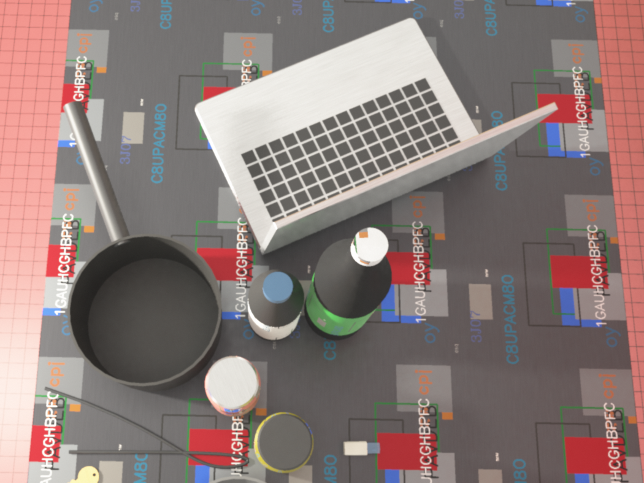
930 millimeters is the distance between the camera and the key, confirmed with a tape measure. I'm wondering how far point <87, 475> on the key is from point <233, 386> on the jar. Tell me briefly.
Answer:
Straight line: 218 millimeters.
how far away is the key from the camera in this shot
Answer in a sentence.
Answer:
You said it's 930 millimeters.
